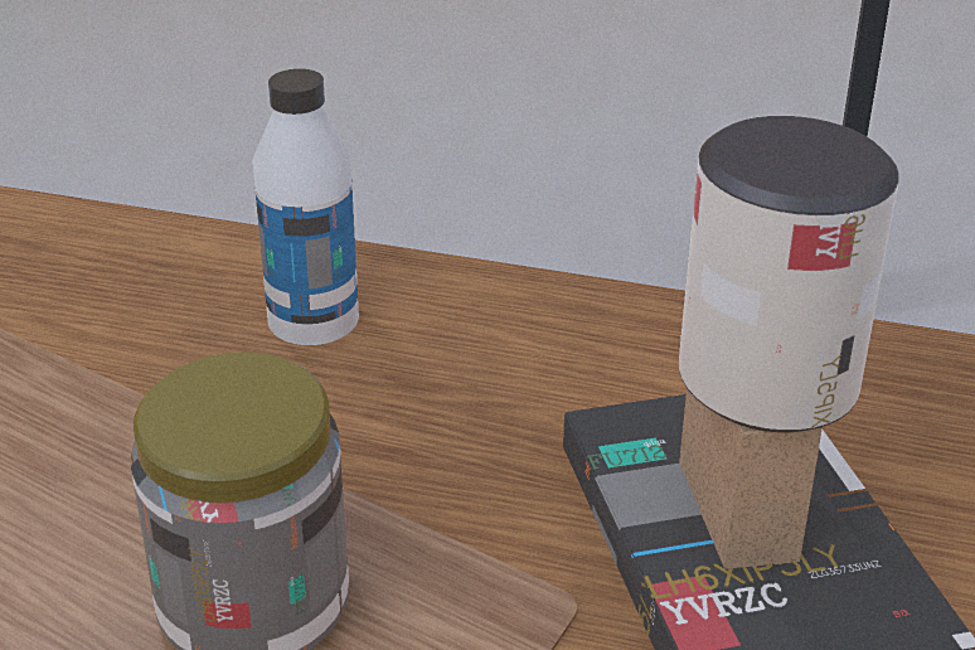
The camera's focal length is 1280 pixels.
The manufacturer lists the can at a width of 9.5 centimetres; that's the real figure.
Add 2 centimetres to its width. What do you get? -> 11.5 centimetres.
